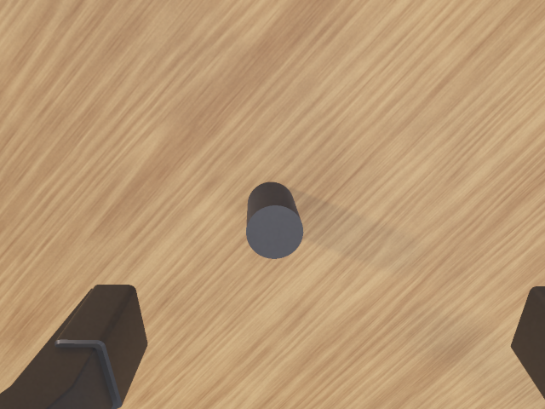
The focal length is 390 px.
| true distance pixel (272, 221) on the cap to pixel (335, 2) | 7.8 cm |
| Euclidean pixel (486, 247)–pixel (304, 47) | 11.2 cm |
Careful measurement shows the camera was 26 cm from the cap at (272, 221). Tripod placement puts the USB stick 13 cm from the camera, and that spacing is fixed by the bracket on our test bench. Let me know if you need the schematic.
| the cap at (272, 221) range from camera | 26 cm |
